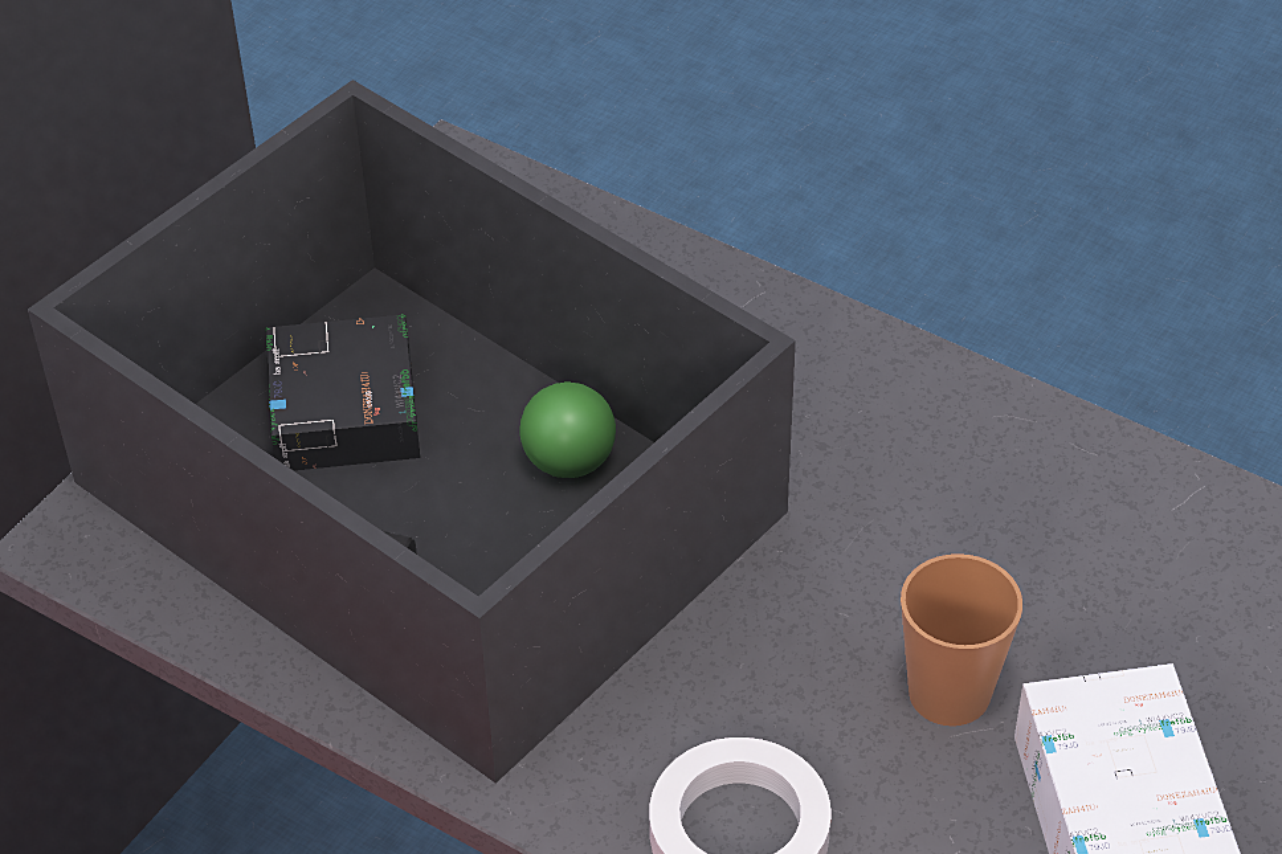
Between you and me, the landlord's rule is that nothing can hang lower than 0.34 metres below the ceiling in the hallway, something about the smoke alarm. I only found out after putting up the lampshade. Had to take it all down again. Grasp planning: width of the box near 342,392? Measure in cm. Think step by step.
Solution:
Depth ~ 183.8 cm
Endpoints: (269, 400), (413, 385)
Size in pixels = sqrt((413 - 269)**2 + (400 - 385)**2) = 145 px
Focal length ~ 2620 px
Real size = depth * size in pixels / focal length = 183.8 * 145 / 2620 = 10.2 cm
